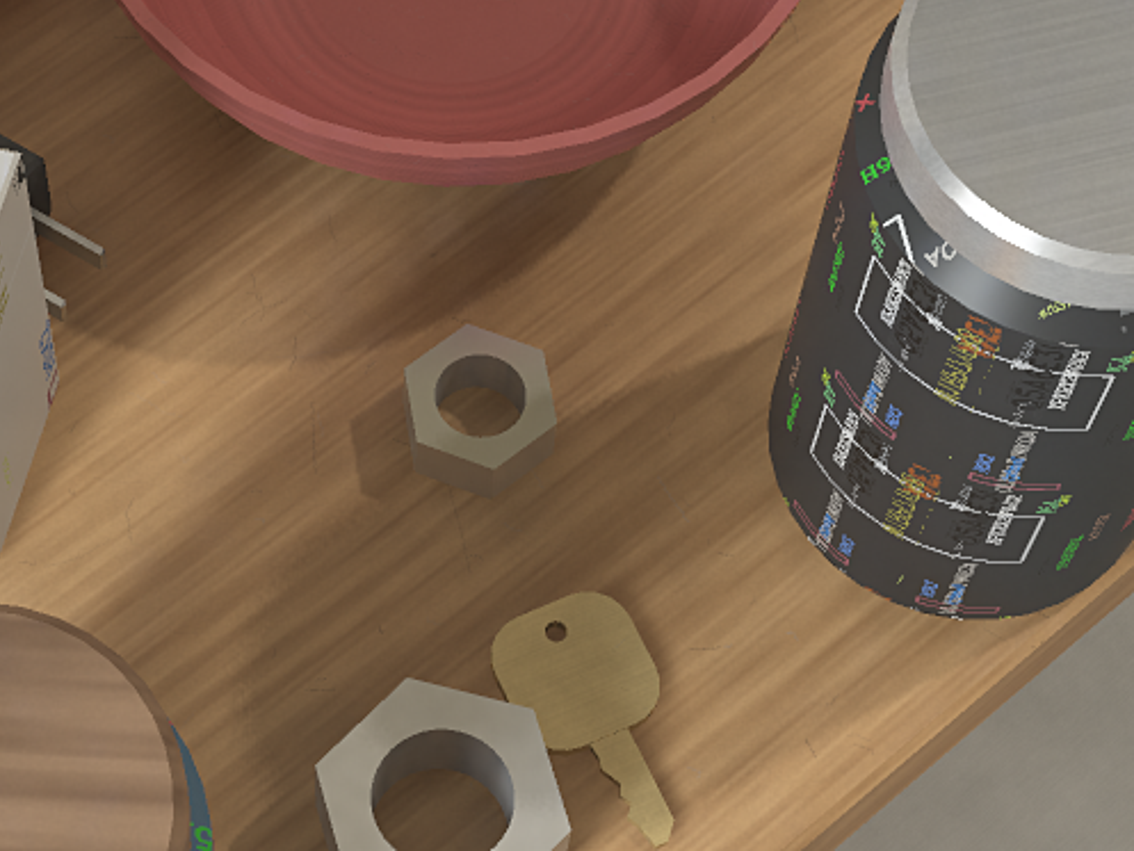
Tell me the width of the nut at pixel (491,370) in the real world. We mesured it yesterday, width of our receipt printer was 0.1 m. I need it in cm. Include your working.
Depth ≈ 58.3 cm
Edges: (407, 423), (551, 399)
Size in the image = √((551 - 407)² + (423 - 399)²) = 146 px
Focal length ≈ 3230 px
Physical size = depth · size in the image / focal length = 58.3 · 146 / 3230 = 2.6 cm
